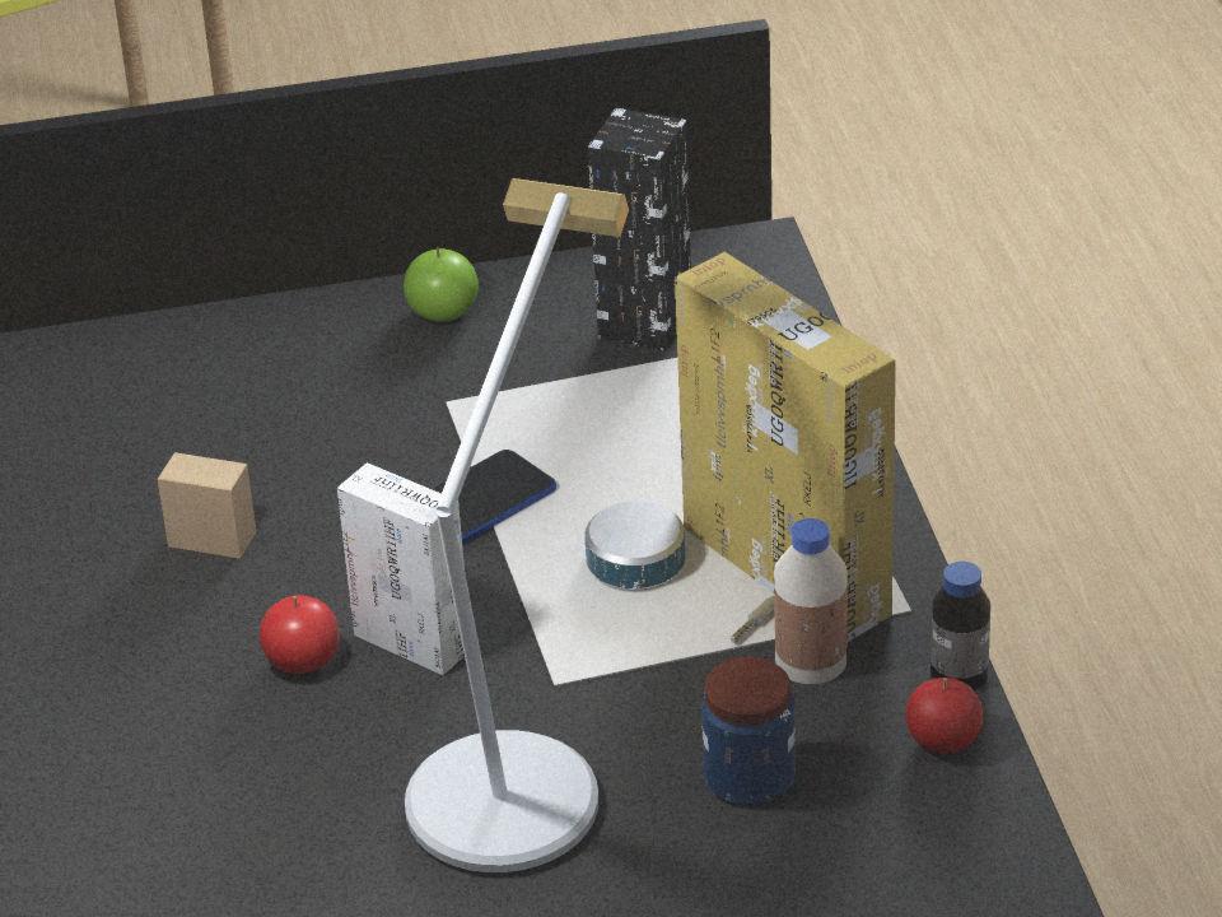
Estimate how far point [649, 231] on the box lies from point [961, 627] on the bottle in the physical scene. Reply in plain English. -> Close to 55cm.
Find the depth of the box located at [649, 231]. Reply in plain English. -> Roughly 300cm.
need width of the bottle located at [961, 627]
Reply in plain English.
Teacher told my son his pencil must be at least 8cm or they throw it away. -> It's about 5cm across.
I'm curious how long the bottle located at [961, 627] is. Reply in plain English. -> 10cm or so.
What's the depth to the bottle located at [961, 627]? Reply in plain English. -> It's 265cm away.
